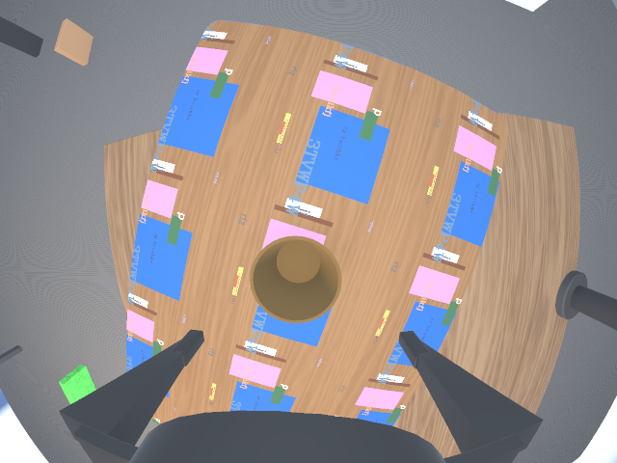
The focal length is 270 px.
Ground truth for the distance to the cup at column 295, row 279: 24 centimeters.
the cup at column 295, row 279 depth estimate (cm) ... 24
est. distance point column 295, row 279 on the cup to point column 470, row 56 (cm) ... 122.3
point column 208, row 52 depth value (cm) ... 21.7
